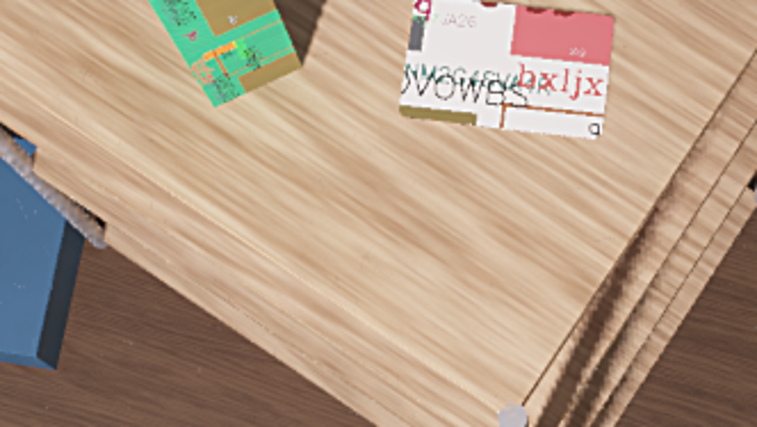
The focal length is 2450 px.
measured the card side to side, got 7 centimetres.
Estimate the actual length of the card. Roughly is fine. About 11 centimetres
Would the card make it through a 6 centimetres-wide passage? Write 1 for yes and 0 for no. 0
